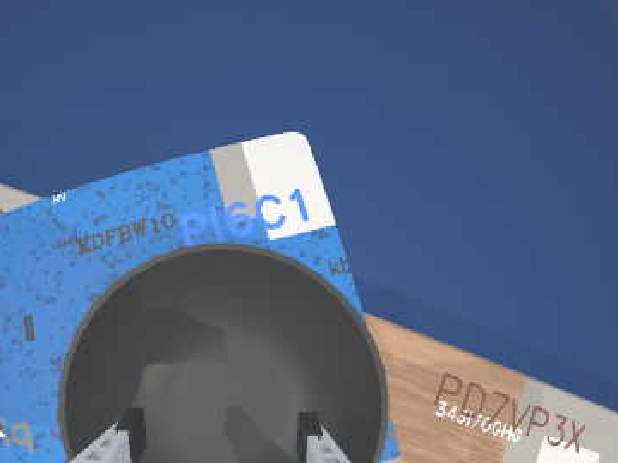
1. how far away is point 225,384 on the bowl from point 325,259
About 81 mm.
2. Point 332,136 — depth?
About 951 mm.
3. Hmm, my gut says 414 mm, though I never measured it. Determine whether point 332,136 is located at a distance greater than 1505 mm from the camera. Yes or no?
No.
